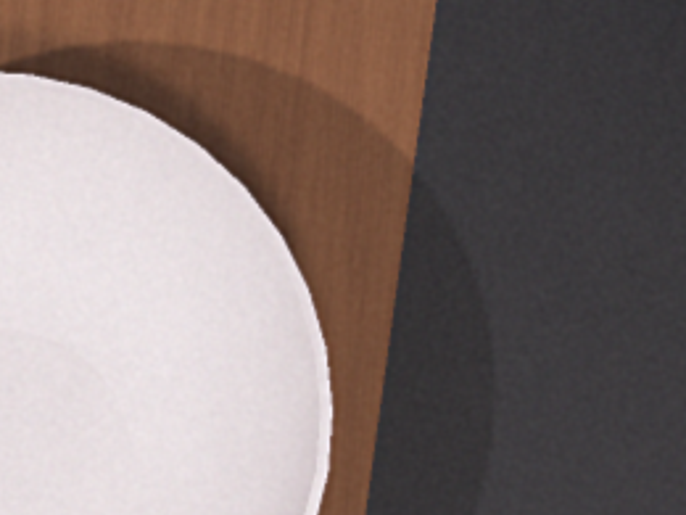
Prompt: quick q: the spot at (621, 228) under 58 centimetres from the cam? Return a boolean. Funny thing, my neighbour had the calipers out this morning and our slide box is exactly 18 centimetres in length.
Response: false

